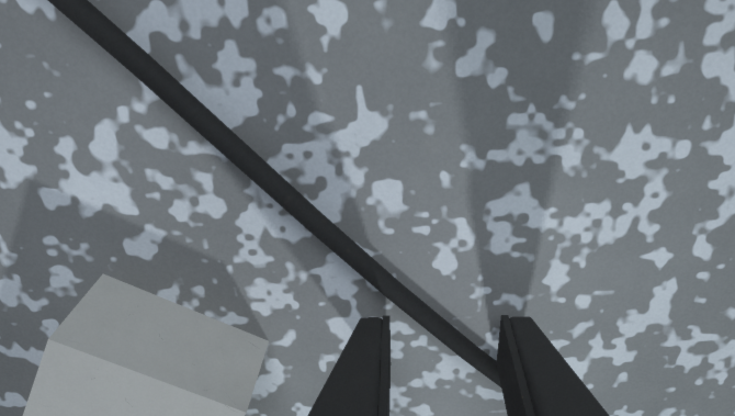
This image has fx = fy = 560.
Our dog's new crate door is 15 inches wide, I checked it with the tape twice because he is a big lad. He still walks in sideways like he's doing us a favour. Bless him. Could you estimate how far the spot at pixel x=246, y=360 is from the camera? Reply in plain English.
I'd estimate 5.3 inches.
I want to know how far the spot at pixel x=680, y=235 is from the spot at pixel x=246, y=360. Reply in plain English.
About 4.1 inches apart.
